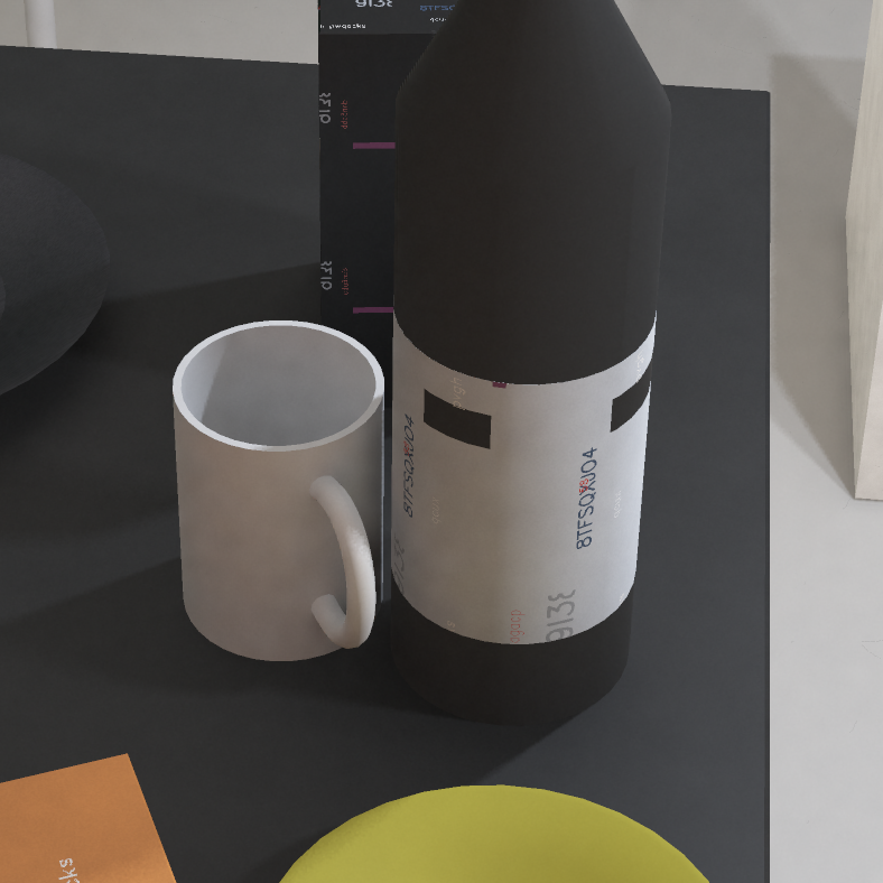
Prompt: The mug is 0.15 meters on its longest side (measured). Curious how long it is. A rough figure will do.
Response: 0.15 meters

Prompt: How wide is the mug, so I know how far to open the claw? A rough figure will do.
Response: 0.09 meters

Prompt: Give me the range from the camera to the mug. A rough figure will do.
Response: 1.25 meters

